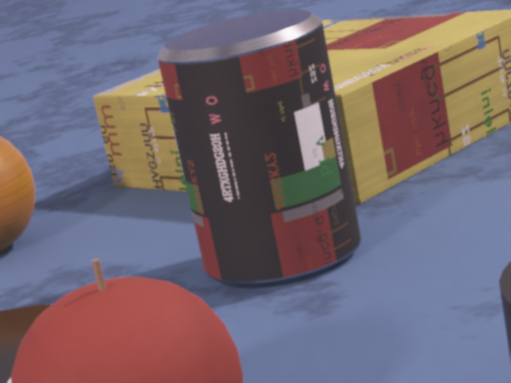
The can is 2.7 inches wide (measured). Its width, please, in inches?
2.7 inches
